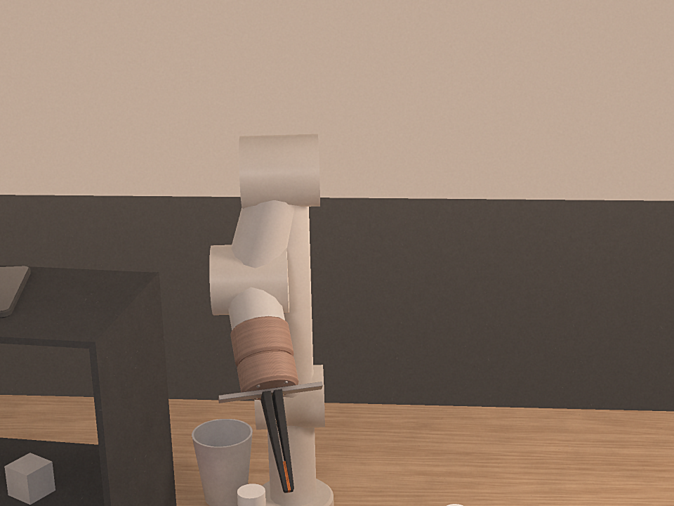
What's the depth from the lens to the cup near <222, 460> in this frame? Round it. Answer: ~1.8 meters
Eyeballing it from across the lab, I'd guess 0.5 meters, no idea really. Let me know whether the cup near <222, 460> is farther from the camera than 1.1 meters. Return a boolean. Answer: true
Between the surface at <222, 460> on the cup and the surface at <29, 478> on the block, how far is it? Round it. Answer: ~0.4 meters
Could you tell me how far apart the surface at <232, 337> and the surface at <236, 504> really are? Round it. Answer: ~0.4 meters
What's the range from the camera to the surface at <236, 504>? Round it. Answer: ~1.8 meters
